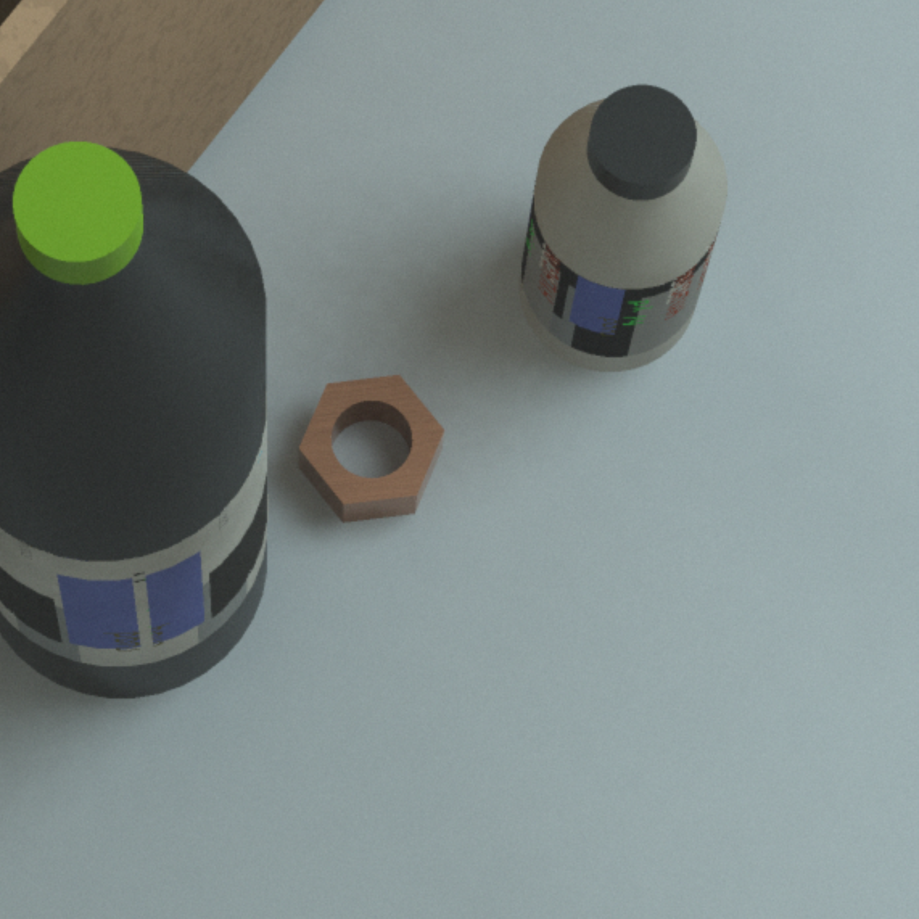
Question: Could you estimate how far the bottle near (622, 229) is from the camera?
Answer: 1192 mm

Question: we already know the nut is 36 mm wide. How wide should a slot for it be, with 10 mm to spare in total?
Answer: 46 mm

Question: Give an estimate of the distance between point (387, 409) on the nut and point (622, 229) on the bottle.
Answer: 106 mm

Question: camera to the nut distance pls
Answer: 1175 mm

